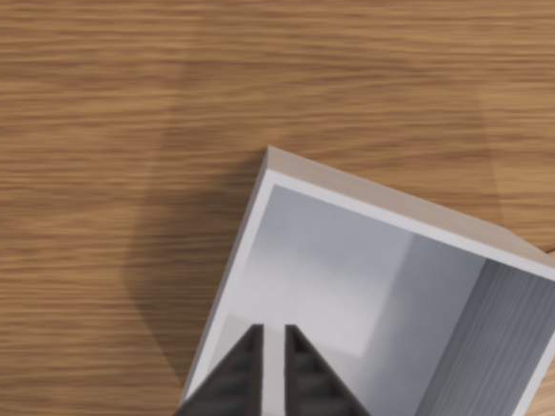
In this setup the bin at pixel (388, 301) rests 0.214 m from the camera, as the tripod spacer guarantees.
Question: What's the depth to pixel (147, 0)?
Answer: 0.191 m

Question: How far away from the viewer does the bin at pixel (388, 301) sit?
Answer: 0.214 m

